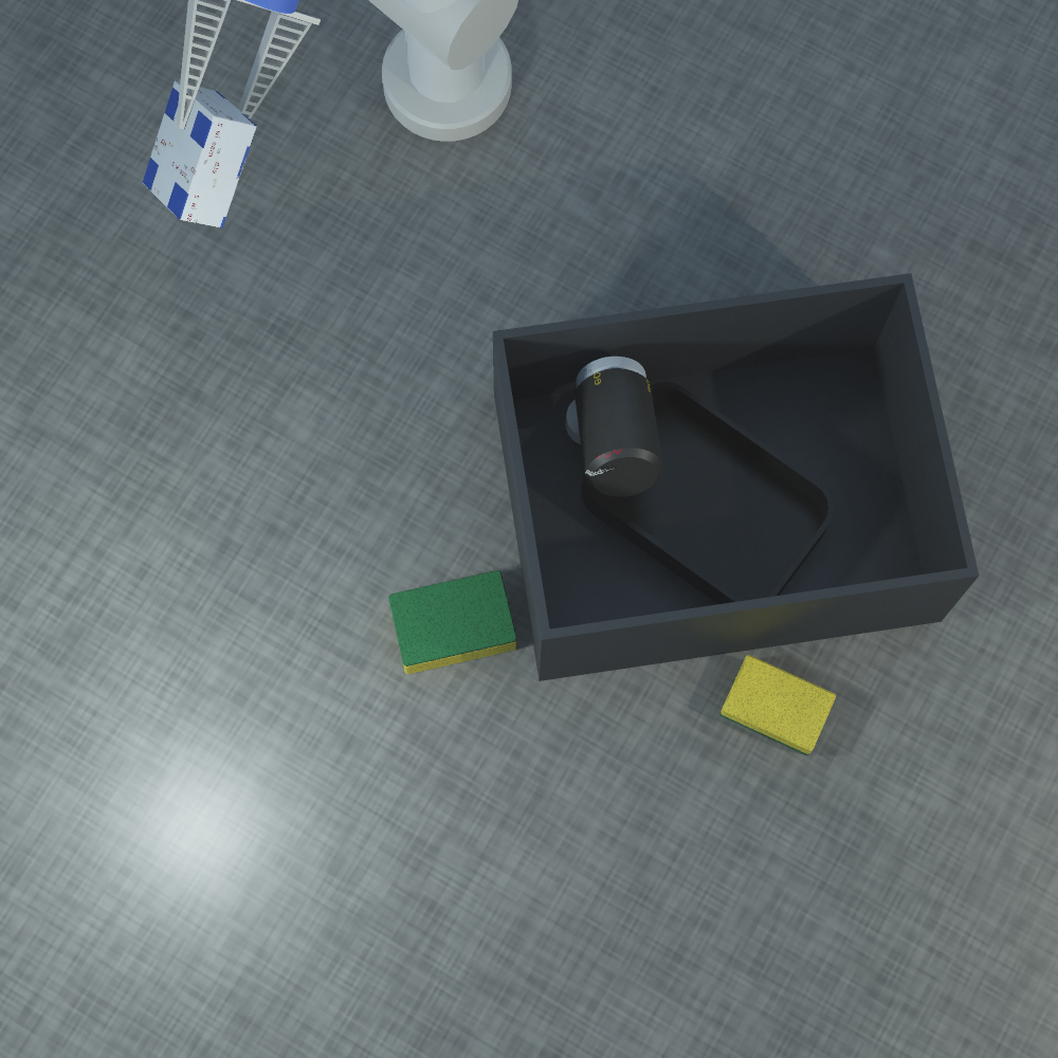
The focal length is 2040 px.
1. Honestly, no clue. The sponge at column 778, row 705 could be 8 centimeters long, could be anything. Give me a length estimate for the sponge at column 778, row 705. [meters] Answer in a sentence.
The longest visible dimension of the sponge at column 778, row 705 is 0.09 metres.
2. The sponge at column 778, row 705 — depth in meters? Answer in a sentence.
The z-distance from the camera to the sponge at column 778, row 705 is 1.95 metres.
